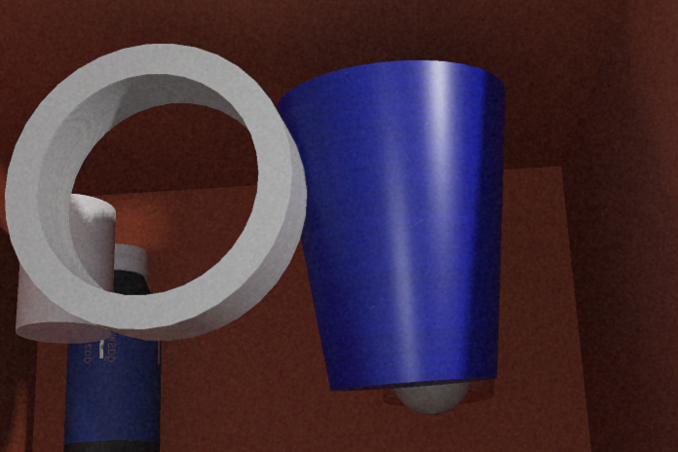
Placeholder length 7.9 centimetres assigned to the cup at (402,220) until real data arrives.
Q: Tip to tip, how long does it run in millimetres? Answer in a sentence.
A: Along its longest axis, the cup at (402,220) measures 107 mm.
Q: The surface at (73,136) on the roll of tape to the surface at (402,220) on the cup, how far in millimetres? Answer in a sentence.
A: Measured point to point, the surface at (73,136) on the roll of tape and the surface at (402,220) on the cup are 119 mm apart.
